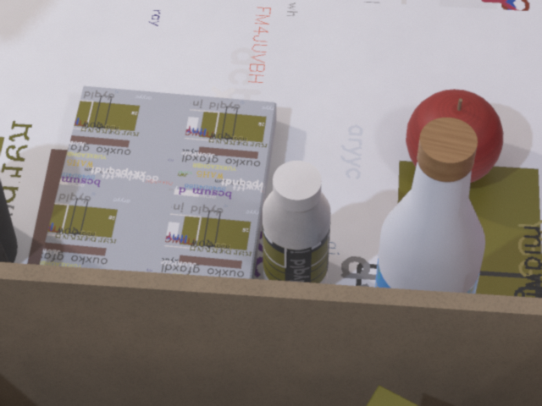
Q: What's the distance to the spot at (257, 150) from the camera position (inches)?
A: roughly 39.5 inches
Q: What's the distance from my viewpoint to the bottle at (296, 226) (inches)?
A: roughly 34.9 inches
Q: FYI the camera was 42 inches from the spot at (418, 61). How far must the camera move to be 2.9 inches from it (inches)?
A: 39.1 inches
